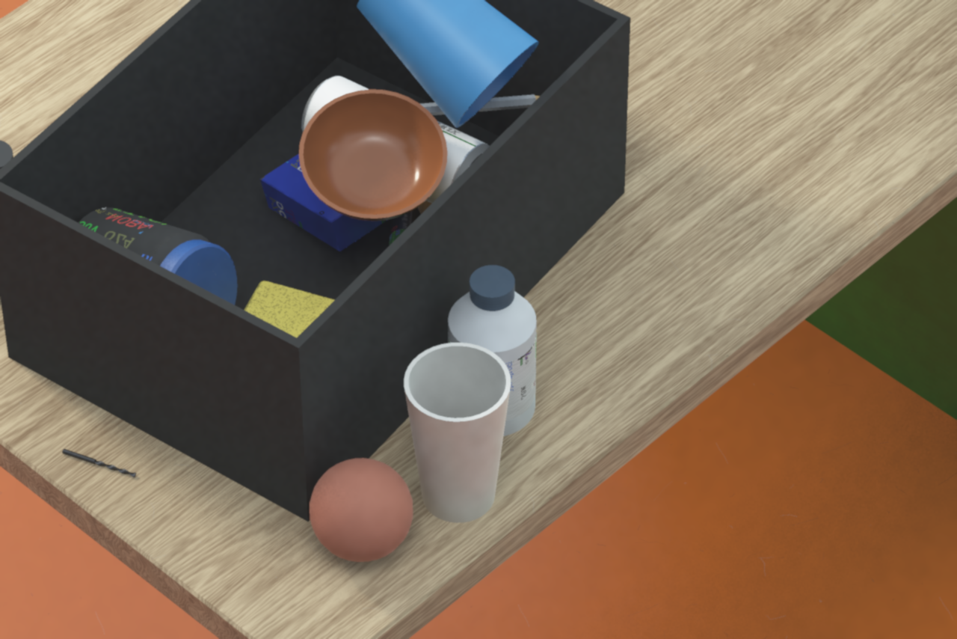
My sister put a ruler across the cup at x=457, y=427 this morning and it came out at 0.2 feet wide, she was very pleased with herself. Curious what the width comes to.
0.2 feet
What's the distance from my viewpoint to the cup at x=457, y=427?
About 8.2 feet
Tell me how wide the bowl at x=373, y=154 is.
About 0.3 feet
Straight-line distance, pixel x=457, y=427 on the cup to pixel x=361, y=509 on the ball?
About 0.3 feet
